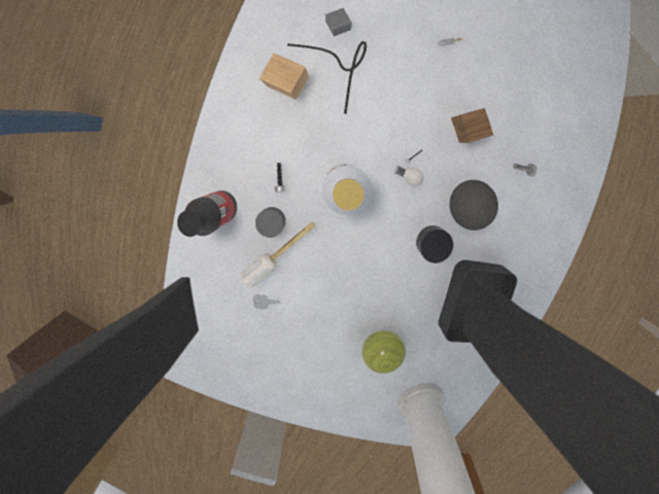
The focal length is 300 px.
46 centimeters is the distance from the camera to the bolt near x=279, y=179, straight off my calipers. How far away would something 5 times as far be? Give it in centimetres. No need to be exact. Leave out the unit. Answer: 230
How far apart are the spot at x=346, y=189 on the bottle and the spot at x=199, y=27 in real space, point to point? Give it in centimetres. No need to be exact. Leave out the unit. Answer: 163
